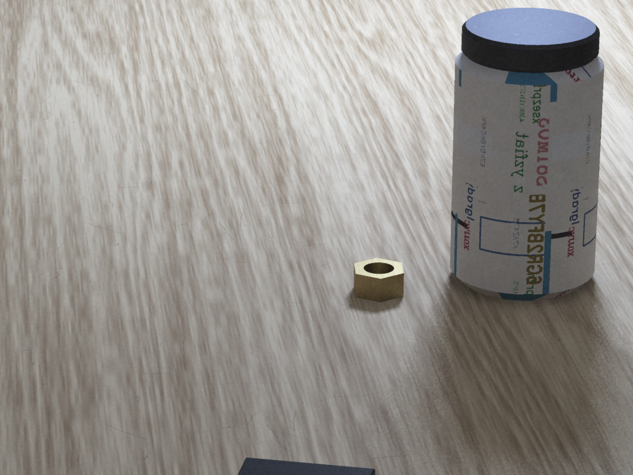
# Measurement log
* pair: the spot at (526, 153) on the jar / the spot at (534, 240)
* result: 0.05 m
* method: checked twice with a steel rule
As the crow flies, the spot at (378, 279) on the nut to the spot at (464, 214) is 0.06 m.
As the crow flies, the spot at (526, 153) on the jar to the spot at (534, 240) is 0.05 m.
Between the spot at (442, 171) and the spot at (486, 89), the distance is 0.24 m.
